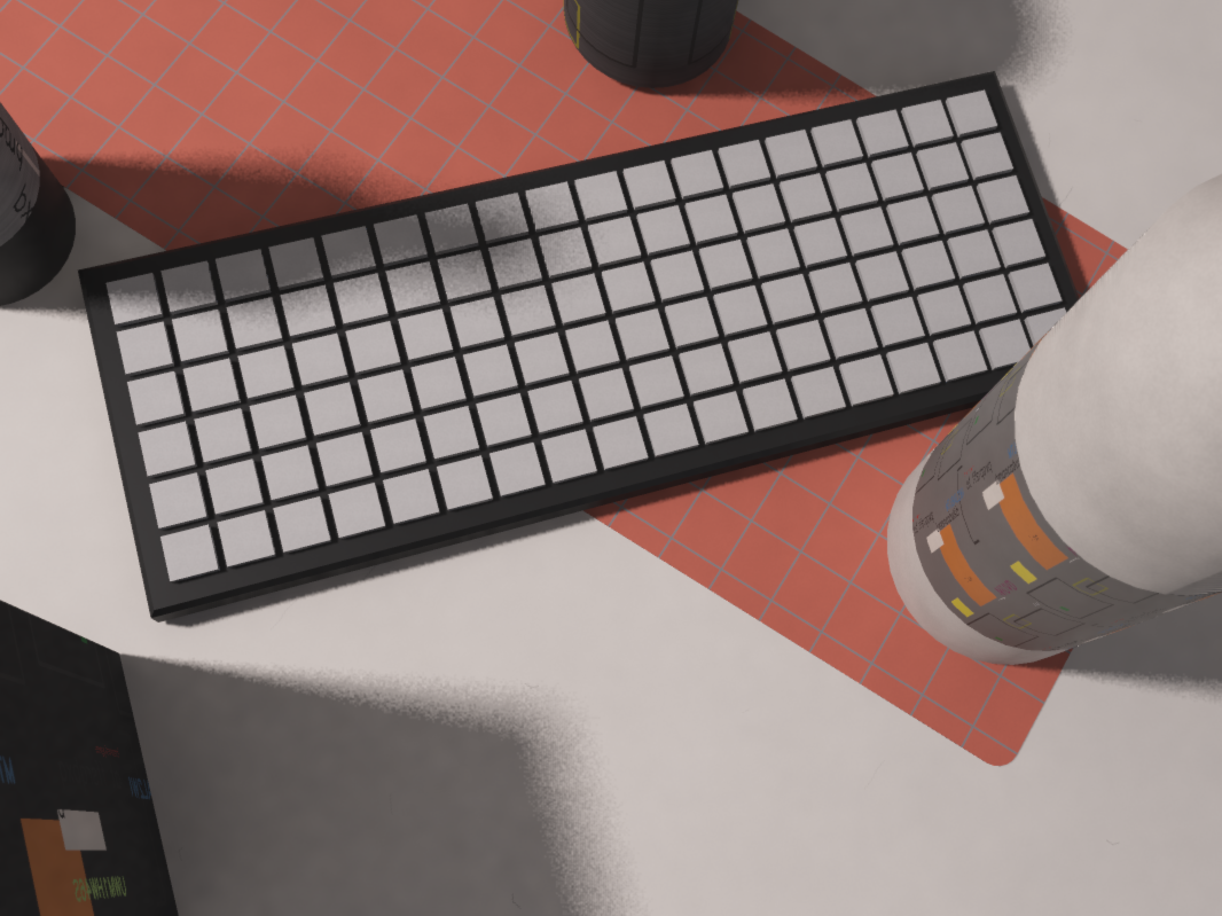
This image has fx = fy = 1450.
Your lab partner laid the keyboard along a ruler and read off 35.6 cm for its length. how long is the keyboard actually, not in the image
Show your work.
Real size = 35.6 cm (from the question)
Answer: 35.6 cm
